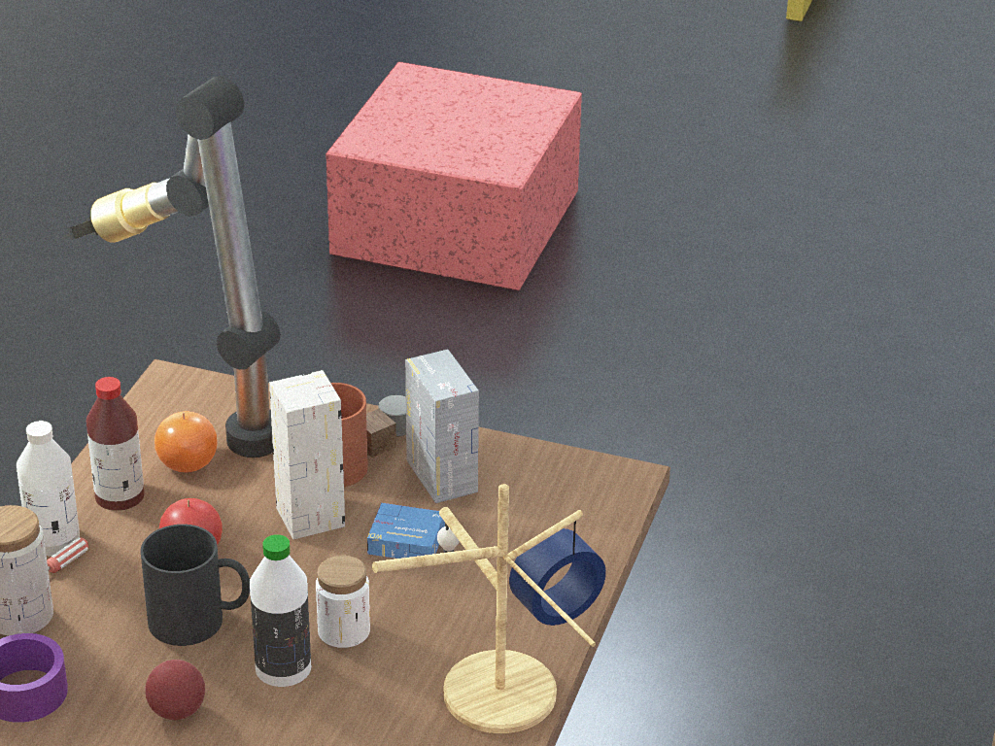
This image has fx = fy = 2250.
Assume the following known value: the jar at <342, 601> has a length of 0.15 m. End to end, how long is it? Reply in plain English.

0.15 m.

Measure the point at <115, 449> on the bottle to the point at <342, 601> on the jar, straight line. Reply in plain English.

It comes to 0.54 m.

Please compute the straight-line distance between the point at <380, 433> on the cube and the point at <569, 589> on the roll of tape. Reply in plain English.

It comes to 0.61 m.

